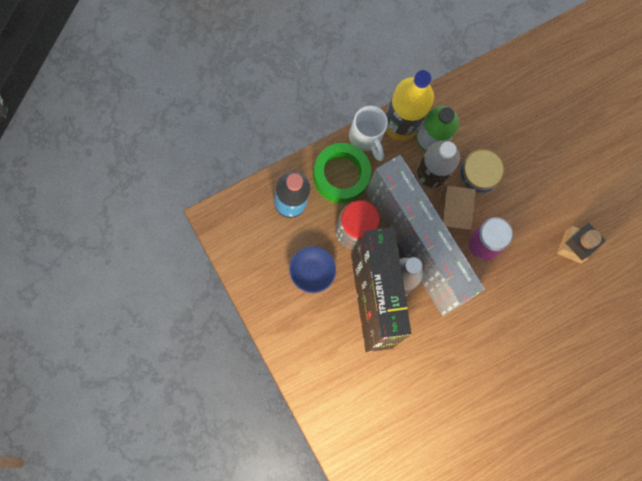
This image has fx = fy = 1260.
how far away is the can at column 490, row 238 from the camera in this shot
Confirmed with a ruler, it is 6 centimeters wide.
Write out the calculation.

Real size = 6.0 cm (your figure)
Opposite edges: (479, 227), (502, 250)
Apparent size = √((502 − 479)² + (250 − 227)²) = 33 px
Distance = focal length × real size ÷ apparent size = 1260 × 6.0 ÷ 33 = 229.1 cm
